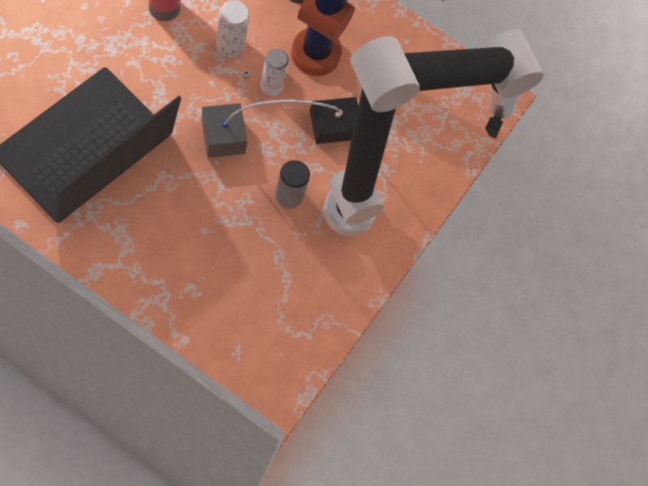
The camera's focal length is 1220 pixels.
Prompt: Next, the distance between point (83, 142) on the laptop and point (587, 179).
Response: 1.62 m

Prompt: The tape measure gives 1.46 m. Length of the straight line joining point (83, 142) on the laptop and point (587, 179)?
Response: 1.46 m

